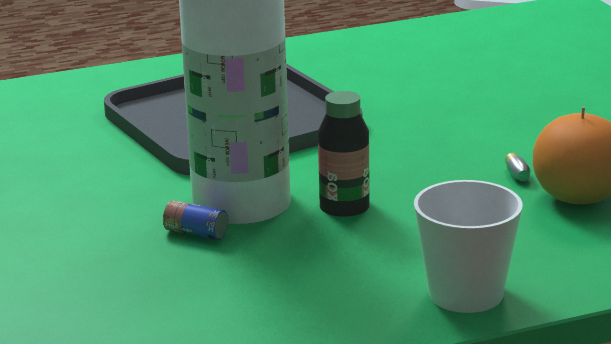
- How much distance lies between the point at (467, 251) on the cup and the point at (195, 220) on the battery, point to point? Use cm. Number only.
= 26
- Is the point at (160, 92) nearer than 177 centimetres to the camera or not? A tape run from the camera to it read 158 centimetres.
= Yep
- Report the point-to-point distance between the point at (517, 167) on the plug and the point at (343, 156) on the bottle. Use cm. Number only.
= 17
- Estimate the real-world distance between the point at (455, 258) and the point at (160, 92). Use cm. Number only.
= 53
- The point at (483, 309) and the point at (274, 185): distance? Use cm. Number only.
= 24
